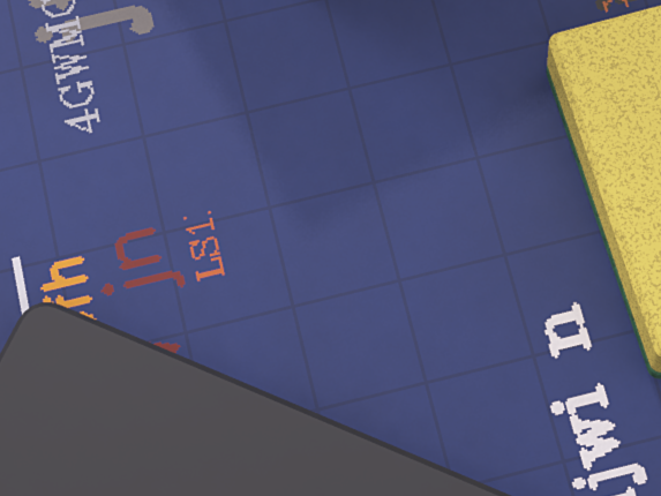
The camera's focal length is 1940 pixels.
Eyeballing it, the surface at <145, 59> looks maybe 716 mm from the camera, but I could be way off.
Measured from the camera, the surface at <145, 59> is 622 mm away.
